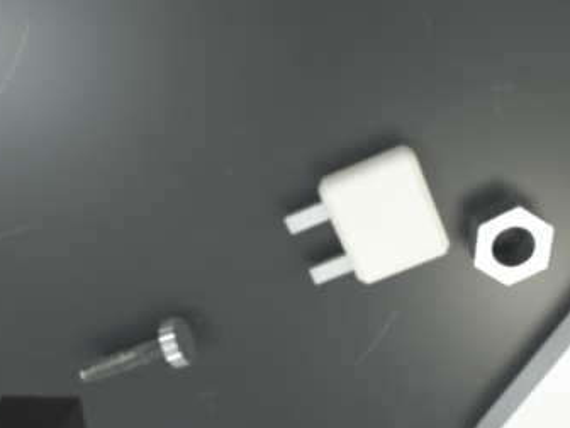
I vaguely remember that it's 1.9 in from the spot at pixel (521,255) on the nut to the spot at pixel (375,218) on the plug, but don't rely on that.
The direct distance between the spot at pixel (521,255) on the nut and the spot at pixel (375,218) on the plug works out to 2.3 in.
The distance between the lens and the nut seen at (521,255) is 9.5 in.
